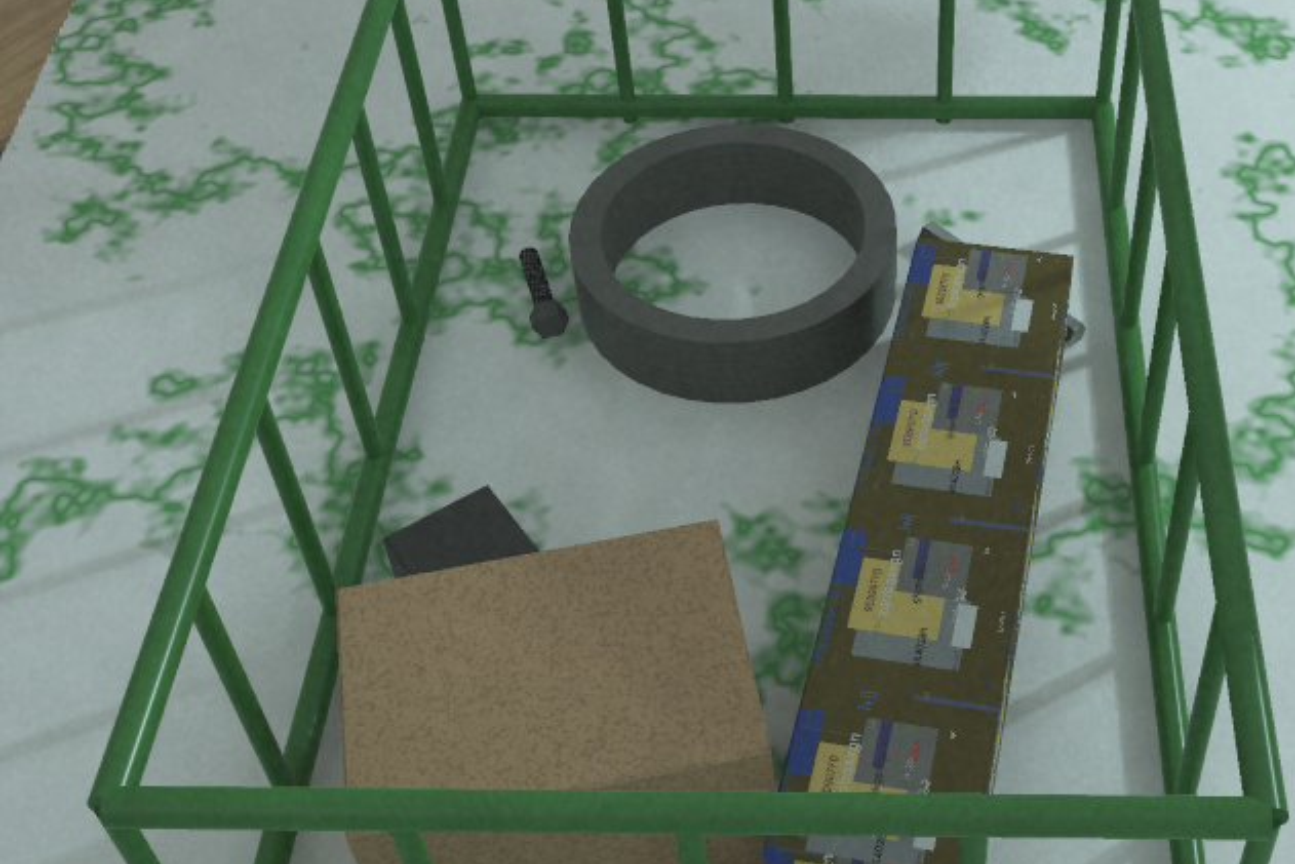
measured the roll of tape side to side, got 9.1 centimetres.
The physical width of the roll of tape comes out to 9.1 centimetres.
